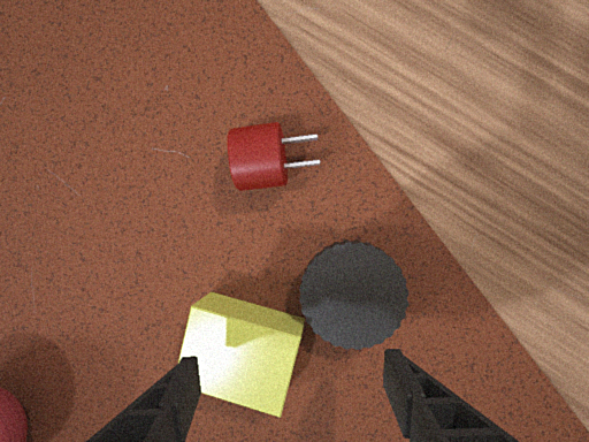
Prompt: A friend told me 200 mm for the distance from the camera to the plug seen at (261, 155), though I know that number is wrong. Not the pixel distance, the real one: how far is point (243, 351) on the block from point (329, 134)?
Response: 120 mm

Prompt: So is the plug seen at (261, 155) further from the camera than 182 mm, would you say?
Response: no

